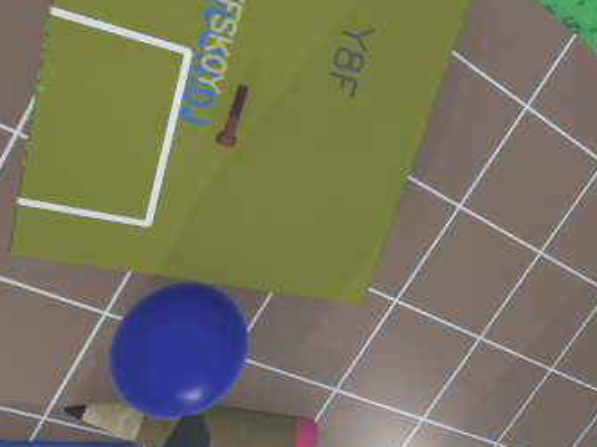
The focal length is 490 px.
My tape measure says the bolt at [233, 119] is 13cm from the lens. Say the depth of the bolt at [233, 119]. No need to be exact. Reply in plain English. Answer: Seen from the camera, the bolt at [233, 119] lies at a depth of 13cm.
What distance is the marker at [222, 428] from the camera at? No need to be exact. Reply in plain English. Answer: The marker at [222, 428] is at a depth of 19cm.
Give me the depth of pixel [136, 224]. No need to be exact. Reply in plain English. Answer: Pixel [136, 224] has a depth from the camera of 14cm.
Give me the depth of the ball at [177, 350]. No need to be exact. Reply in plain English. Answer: The distance from the camera to the ball at [177, 350] is 14cm.
